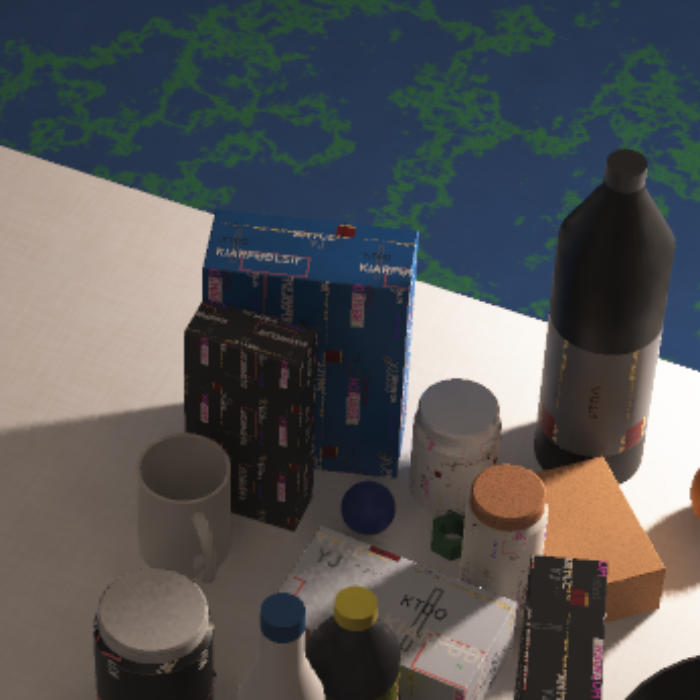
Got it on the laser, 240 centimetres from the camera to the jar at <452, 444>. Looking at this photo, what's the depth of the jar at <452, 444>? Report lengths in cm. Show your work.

Depth ≈ 240.0 cm (as stated)
There's nothing to calculate: the depth is 240.0 cm.
